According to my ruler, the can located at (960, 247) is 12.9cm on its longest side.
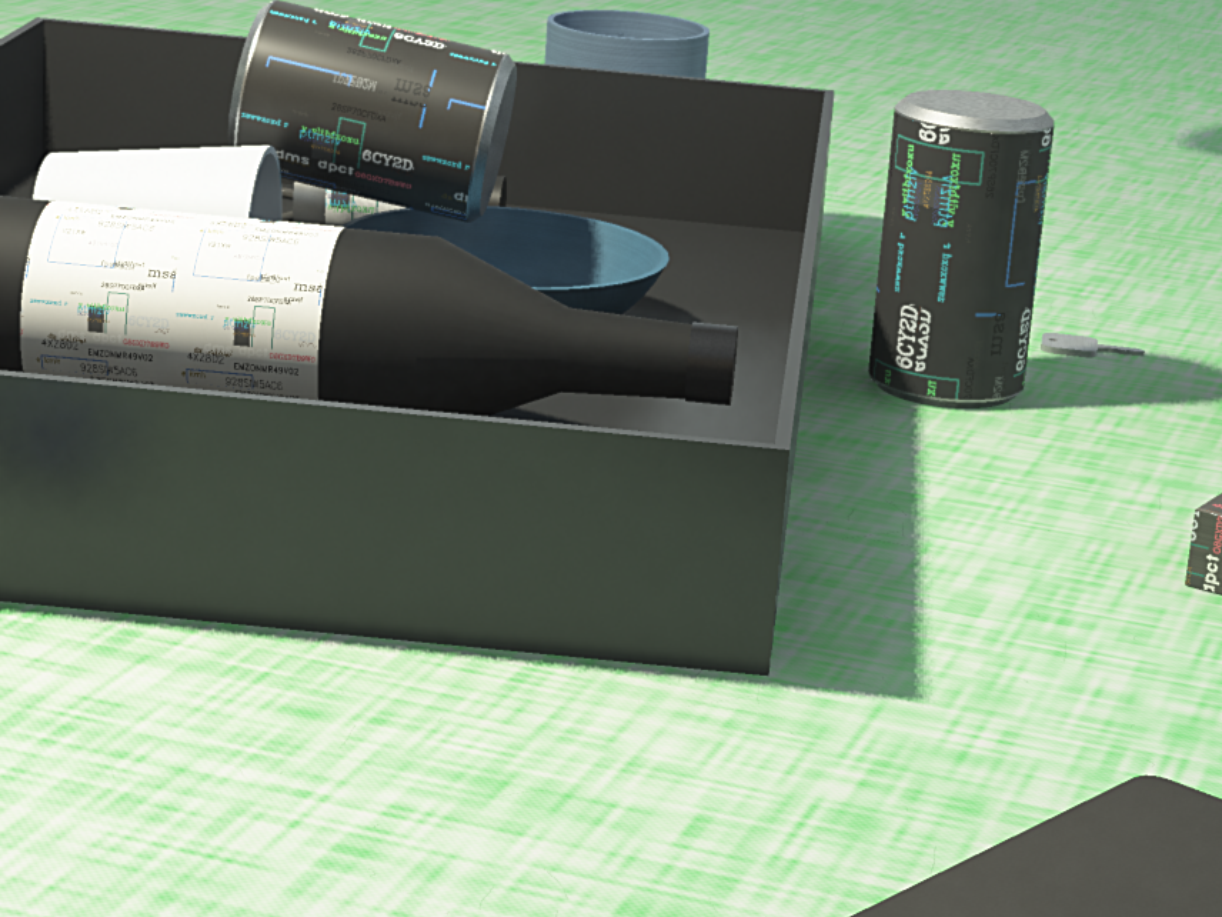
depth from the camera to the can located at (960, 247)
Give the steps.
Actual size ≈ 12.9 cm (given)
Edge pixels: (942, 406), (977, 91)
Size in pixels = √((977 - 942)² + (406 - 91)²) = 317 px
Focal length ≈ 3040 px
Distance from the camera = focal length · actual size / size in pixels = 3040 · 12.9 / 317 = 123.7 cm
